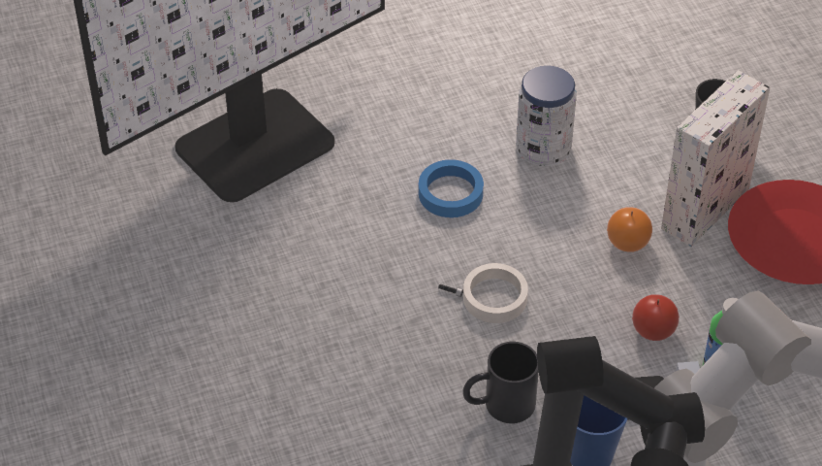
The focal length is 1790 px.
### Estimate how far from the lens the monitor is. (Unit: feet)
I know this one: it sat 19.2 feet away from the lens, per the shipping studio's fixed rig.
19.2

